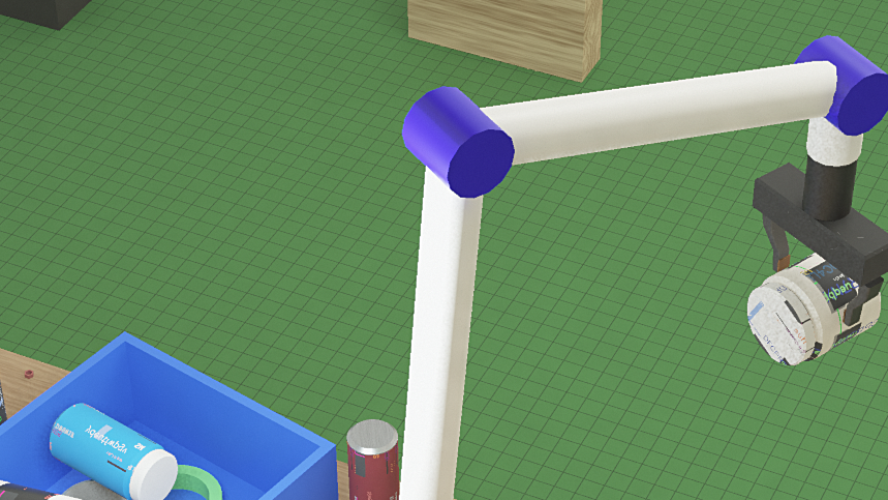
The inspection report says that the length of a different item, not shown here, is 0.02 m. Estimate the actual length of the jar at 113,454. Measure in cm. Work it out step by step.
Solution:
Distance ≈ 243.2 cm
Edge pixels: (55, 421), (170, 488)
Span in pixels = √((170 - 55)² + (488 - 421)²) = 133 px
Focal length ≈ 2350 px
Physical span = distance × span in pixels / focal length = 243.2 × 133 / 2350 = 13.8 cm
